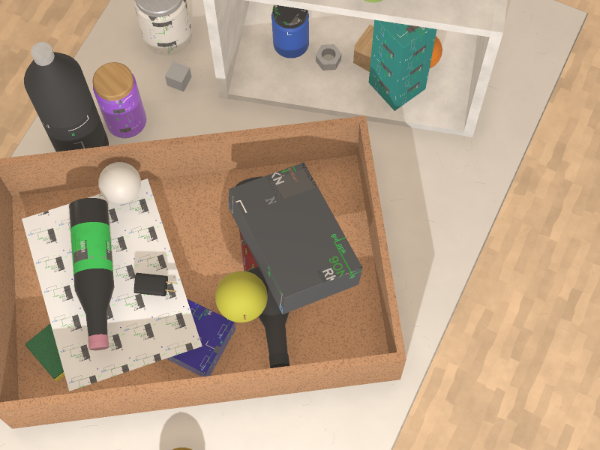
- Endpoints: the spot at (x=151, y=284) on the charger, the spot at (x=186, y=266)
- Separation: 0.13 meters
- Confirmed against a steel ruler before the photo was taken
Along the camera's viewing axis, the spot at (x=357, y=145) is 2.45 meters out.
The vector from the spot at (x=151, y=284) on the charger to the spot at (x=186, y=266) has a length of 0.13 meters.
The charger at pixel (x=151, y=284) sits 2.29 meters from the camera.
